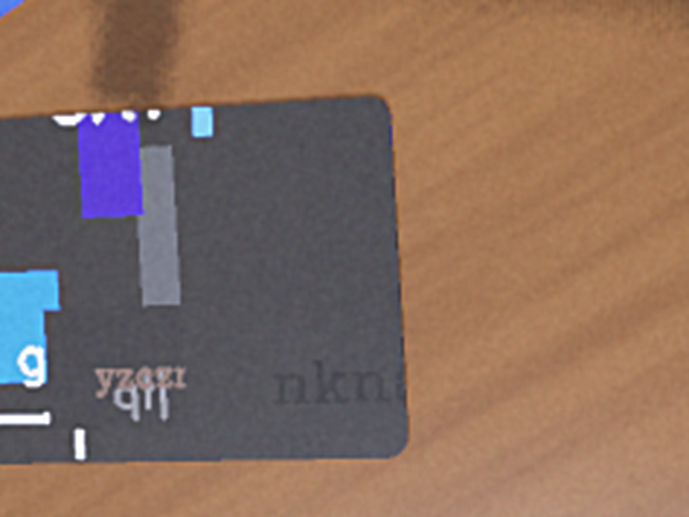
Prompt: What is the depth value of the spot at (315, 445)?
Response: 19.3 centimeters

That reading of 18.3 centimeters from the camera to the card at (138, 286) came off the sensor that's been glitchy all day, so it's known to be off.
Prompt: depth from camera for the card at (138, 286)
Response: 19.7 centimeters

